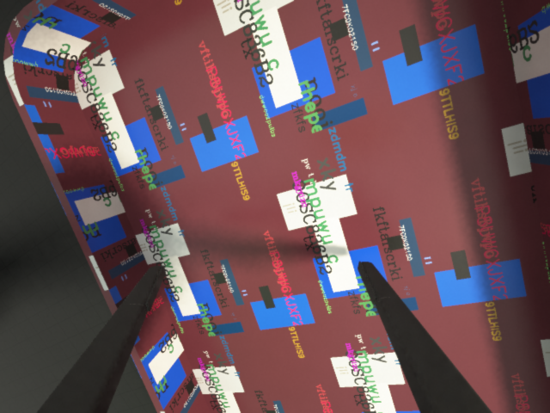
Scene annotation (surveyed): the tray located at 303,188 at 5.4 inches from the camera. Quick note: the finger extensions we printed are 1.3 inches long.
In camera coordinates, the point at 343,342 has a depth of 6 inches.
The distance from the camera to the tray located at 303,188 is 5.4 inches.
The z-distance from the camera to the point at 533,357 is 5.1 inches.
